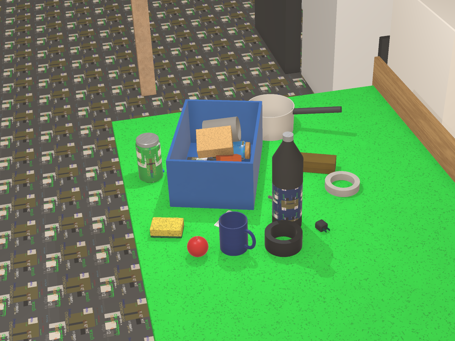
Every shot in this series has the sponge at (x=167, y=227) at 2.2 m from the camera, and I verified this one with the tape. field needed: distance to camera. 2.2 m.
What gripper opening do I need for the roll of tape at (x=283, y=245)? 0.1 m.
